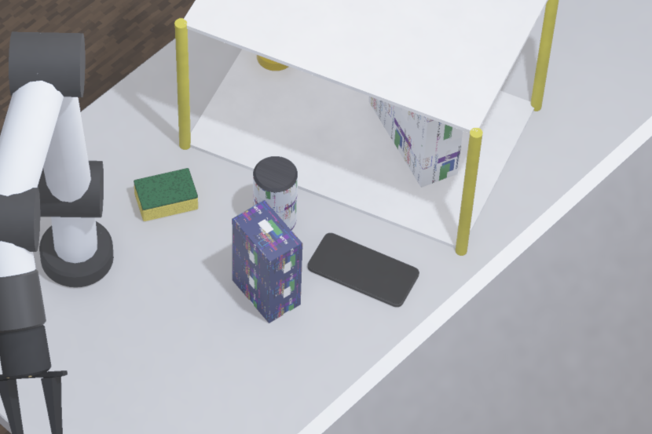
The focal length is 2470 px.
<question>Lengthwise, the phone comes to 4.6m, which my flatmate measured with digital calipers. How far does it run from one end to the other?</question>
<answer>I think there's been a mix-up: it looks like 0.15m, not 4.6m.</answer>
